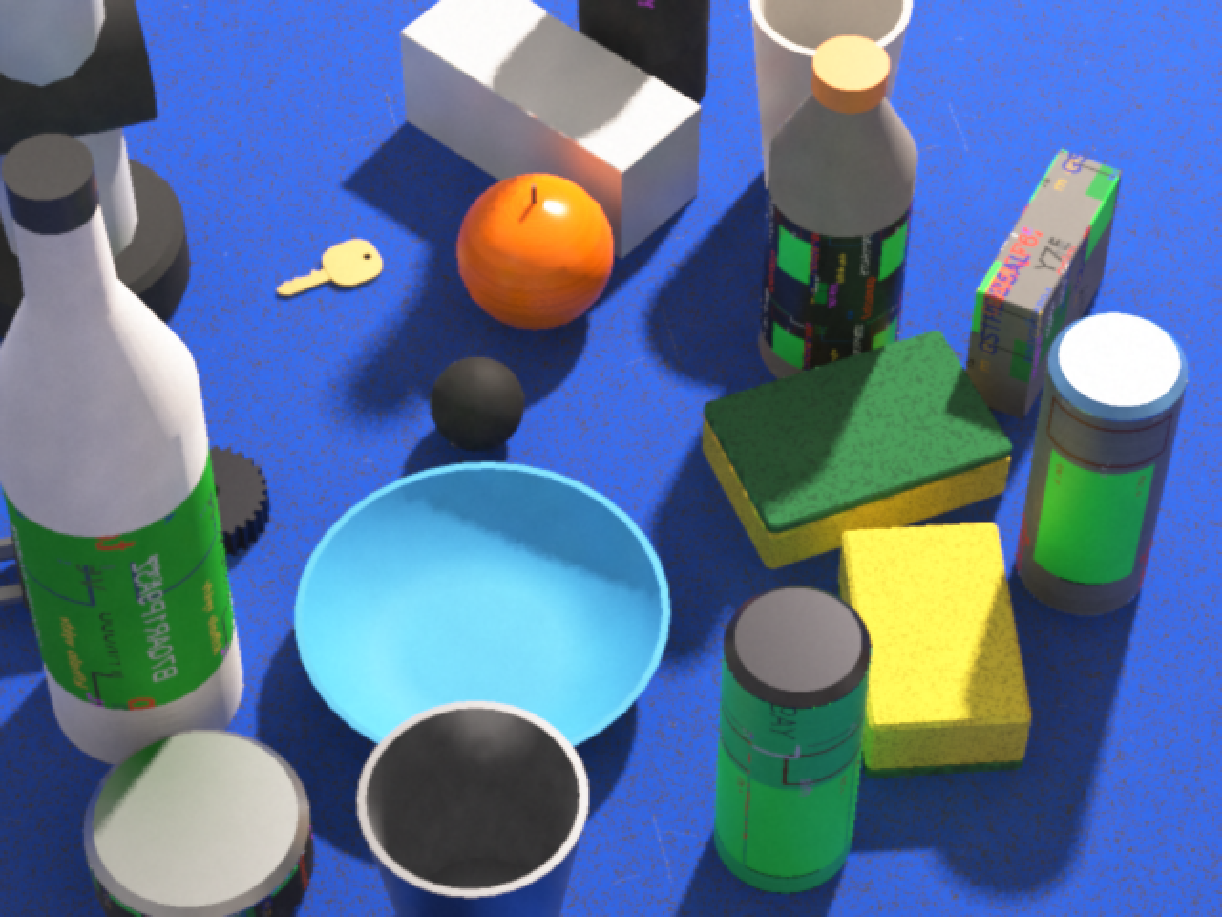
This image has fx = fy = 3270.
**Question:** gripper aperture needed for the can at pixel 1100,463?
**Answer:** 52mm.

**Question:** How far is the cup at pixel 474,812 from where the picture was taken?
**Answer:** 1237mm.

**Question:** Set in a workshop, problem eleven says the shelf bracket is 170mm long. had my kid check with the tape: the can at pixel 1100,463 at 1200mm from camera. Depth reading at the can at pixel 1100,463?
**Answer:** 1200mm.

